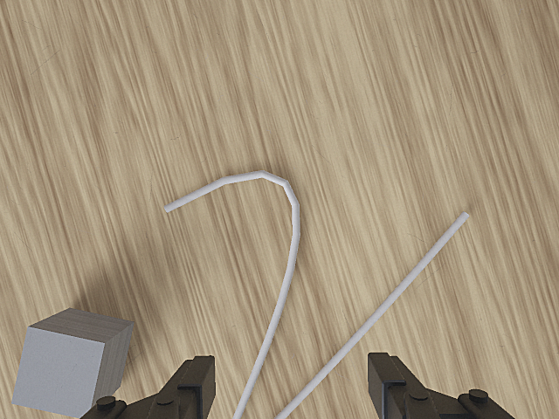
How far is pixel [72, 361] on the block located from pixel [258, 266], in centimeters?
Estimated: 10.8 centimetres.
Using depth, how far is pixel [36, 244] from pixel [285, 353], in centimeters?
That's roughly 16.2 centimetres.
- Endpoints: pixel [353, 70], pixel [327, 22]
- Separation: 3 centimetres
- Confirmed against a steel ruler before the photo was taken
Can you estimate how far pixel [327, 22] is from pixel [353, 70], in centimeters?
No need to estimate: it's 3 centimetres.
